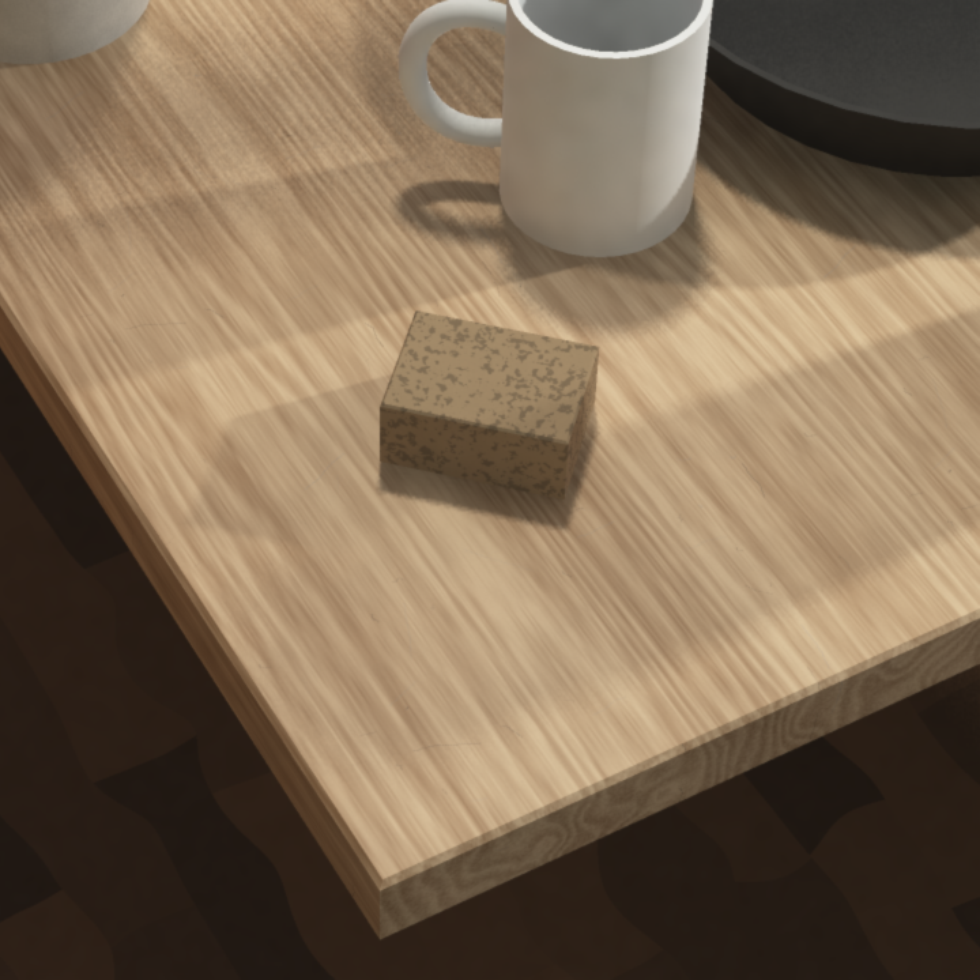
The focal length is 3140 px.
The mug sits 103.6 cm from the camera.
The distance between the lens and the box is 100.1 cm.
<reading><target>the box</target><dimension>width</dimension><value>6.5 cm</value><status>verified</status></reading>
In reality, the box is 6.5 cm wide.
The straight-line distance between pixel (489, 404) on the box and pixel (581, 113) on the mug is 10.7 cm.
